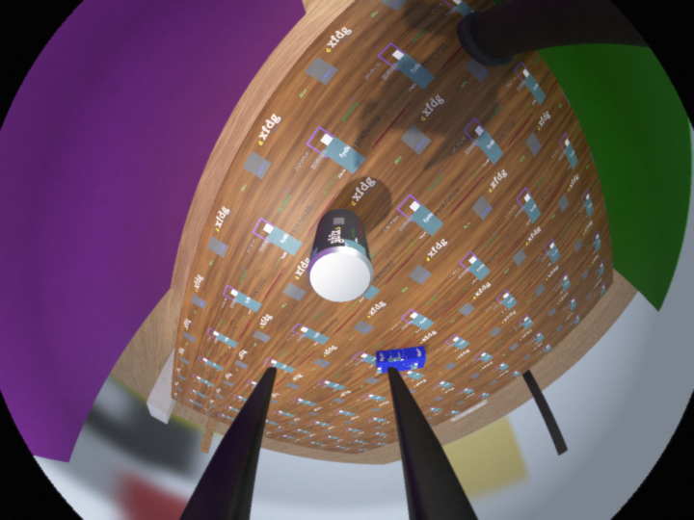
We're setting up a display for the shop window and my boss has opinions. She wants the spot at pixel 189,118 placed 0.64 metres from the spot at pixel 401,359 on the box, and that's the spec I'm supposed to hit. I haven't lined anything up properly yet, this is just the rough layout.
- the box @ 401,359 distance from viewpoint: 0.443 metres
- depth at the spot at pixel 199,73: 0.368 metres
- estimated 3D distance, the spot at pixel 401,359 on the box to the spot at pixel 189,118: 0.858 metres
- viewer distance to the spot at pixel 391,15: 0.17 metres
